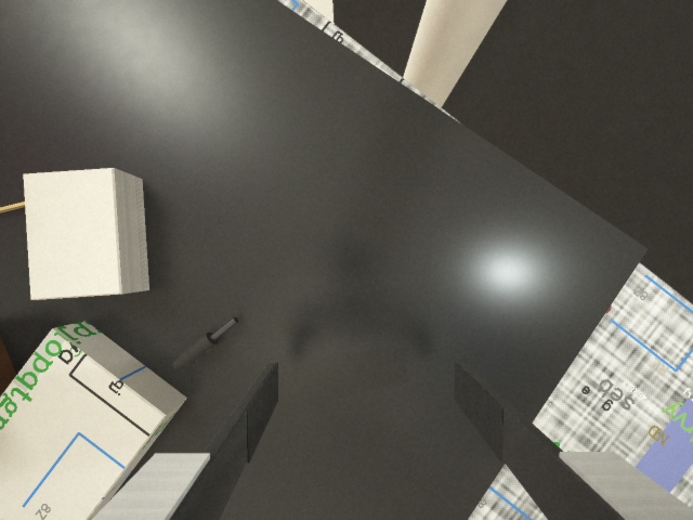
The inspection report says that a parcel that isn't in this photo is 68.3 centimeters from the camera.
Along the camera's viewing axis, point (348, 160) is 16.8 centimeters out.
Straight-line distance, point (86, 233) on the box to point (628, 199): 79.6 centimeters.
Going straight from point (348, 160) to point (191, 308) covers 13 centimeters.
